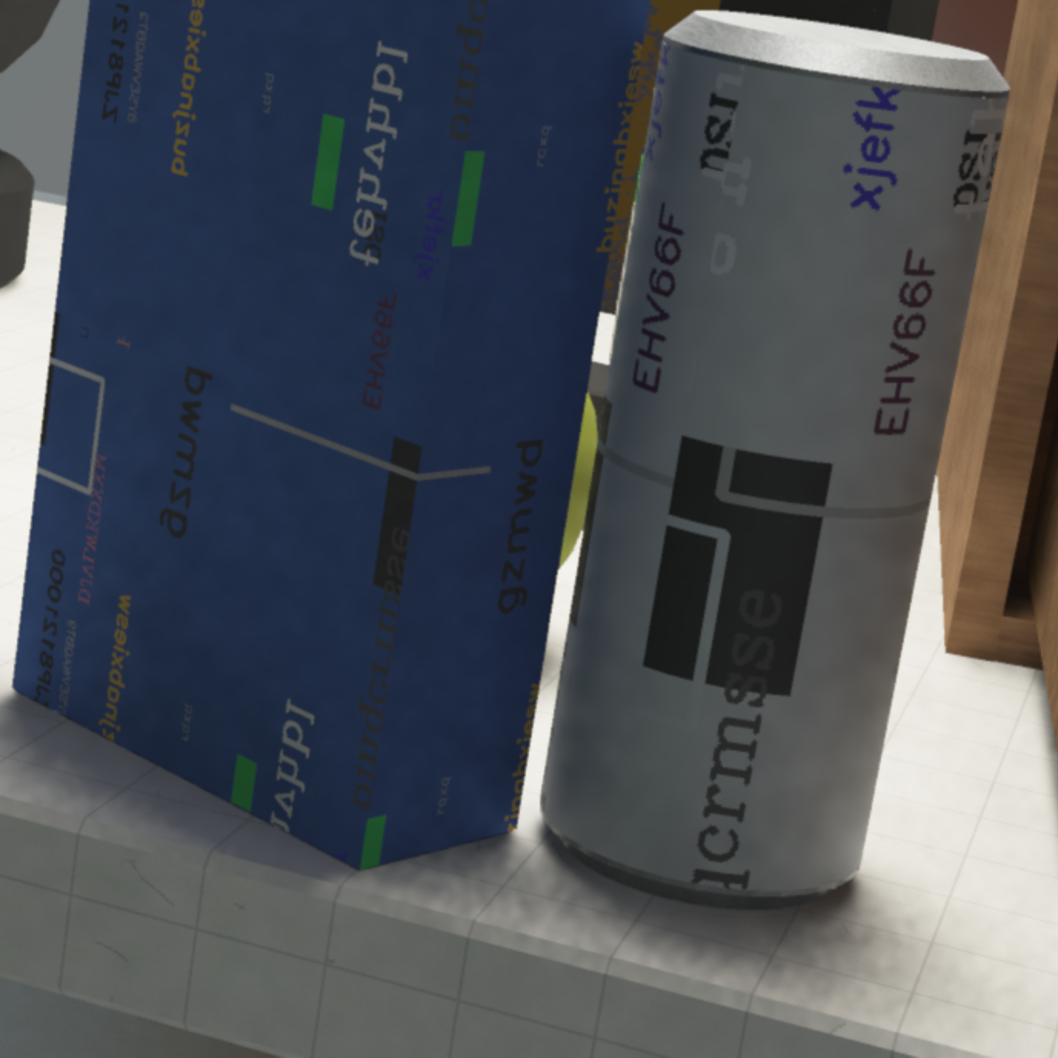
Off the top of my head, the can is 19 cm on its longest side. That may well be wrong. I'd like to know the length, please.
roughly 13.5 cm
